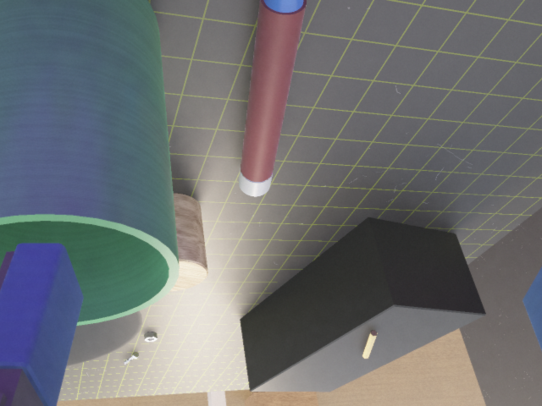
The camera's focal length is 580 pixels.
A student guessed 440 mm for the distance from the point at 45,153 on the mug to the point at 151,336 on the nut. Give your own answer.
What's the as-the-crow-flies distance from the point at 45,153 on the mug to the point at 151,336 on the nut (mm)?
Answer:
About 370 mm.
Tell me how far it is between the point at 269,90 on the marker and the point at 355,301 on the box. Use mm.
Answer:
About 184 mm.
